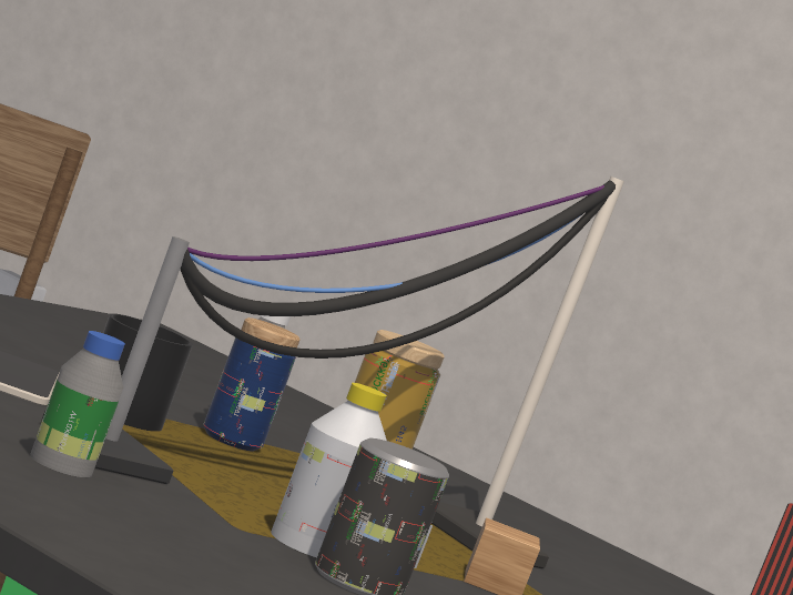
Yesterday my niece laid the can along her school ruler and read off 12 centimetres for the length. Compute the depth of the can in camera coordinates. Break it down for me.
Actual span = 12.0 cm (as stated)
Endpoints: (353, 592), (409, 448)
Span in pixels = √((409 - 353)² + (592 - 448)²) = 155 px
Focal length ≈ 2040 px
Distance from the camera = focal length · actual span / span in pixels = 2040 · 12.0 / 155 = 157.9 cm
